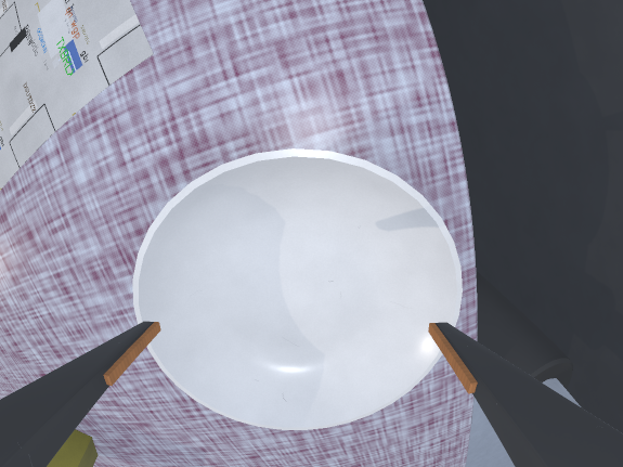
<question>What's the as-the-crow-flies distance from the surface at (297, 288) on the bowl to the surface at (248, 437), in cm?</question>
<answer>14.9</answer>
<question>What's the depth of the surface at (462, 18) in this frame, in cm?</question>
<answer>36</answer>
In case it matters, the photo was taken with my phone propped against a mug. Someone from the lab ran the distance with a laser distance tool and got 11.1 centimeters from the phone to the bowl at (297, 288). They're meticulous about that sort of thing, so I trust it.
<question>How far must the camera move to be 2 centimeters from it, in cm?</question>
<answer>9.1</answer>
